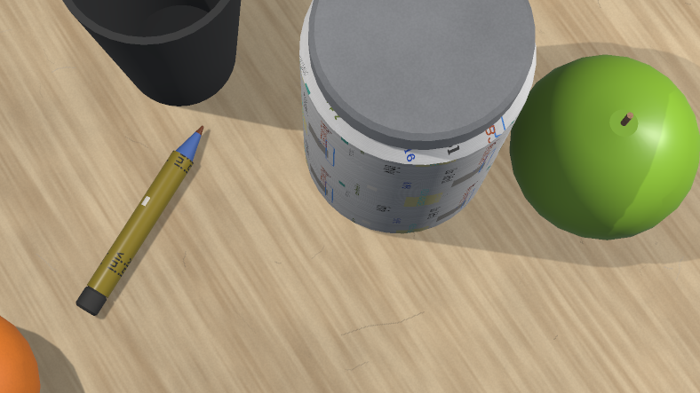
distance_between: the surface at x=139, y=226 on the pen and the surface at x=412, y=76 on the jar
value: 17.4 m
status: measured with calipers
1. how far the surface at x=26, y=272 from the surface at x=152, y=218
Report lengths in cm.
6.1 cm
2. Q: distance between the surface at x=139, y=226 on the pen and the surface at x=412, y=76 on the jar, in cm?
I think there's been a mix-up: it looks like 17.4 cm, not 17.4 m.
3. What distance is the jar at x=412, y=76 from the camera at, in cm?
40.1 cm
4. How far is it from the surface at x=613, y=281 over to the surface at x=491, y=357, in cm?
6.3 cm
